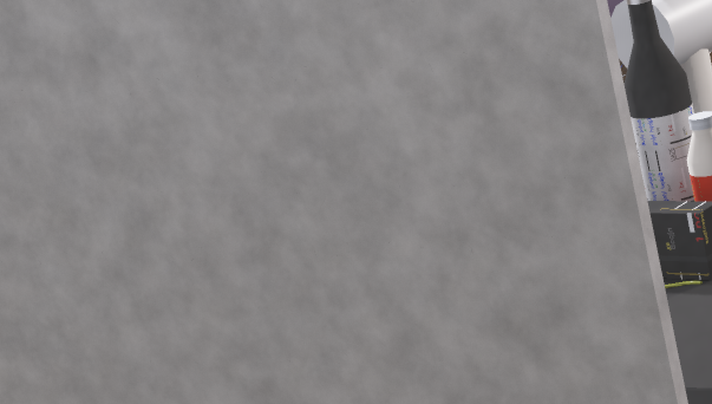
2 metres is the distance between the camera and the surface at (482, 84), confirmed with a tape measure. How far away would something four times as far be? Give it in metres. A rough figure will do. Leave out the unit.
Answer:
8
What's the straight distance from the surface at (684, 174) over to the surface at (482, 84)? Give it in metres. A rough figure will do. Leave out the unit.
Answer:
0.6
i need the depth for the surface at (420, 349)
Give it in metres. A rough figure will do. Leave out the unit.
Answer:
2.1
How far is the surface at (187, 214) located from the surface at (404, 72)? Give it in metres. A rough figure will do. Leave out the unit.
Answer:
0.3
